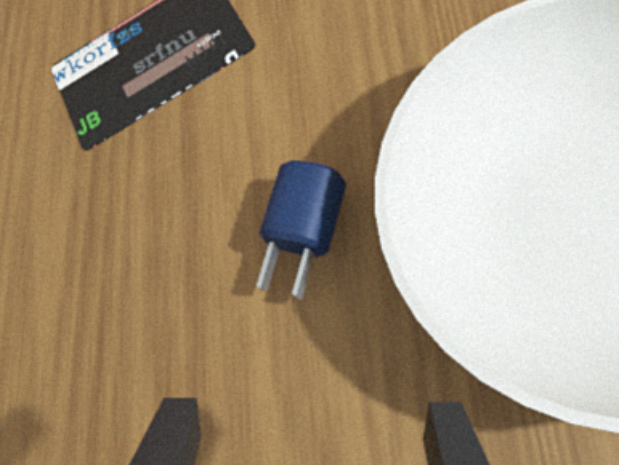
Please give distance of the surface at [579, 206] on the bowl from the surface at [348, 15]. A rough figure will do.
12 cm.
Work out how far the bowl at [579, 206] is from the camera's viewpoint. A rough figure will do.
17 cm.
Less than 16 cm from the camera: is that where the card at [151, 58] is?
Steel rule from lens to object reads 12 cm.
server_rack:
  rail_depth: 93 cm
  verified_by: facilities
Yes.
